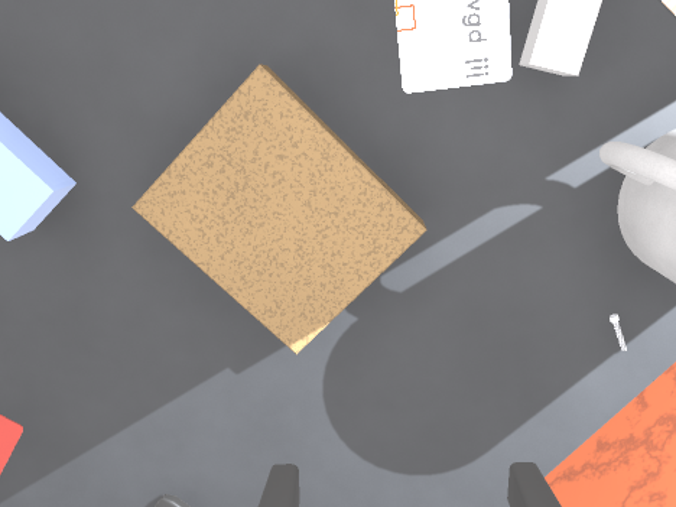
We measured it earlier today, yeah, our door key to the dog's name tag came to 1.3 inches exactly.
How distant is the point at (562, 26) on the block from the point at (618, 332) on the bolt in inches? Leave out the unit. 6.5
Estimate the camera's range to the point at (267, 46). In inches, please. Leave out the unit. 12
